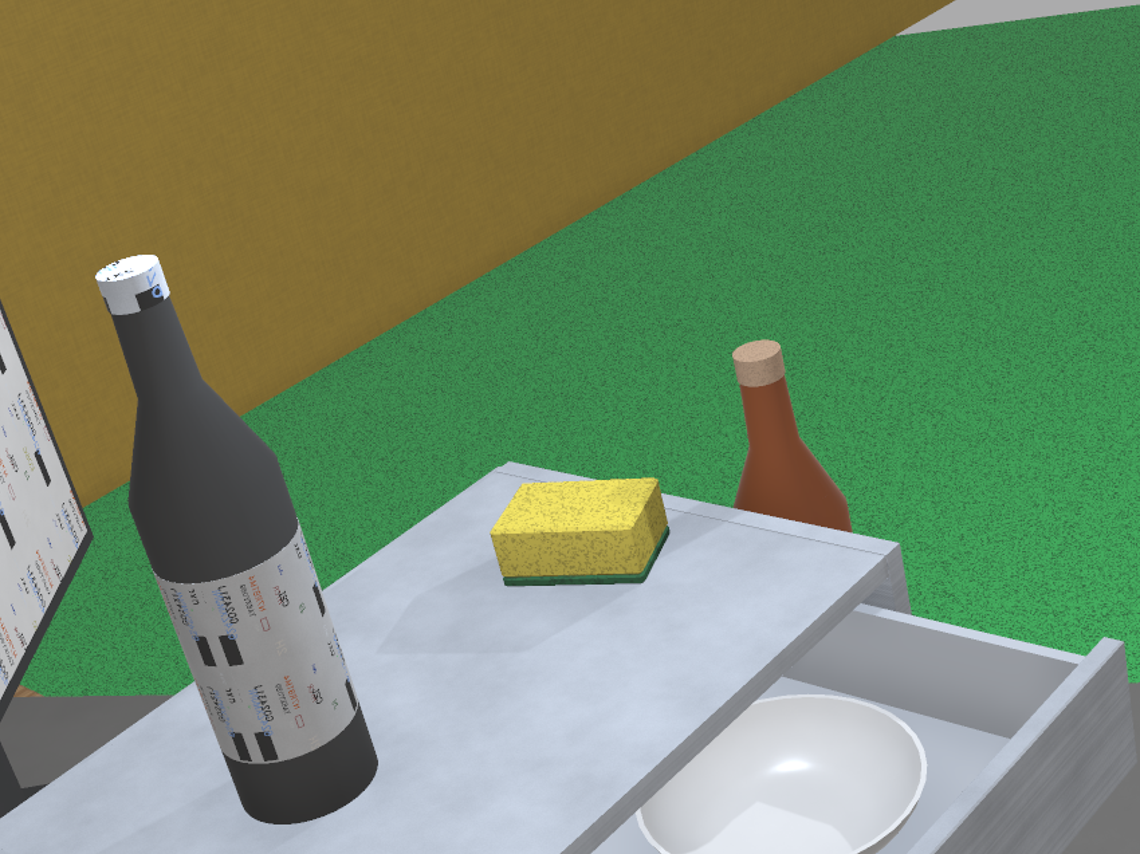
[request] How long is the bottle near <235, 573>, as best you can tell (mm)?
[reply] 306 mm.
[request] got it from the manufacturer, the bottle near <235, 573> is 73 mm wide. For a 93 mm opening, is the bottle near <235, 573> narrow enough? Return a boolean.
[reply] True
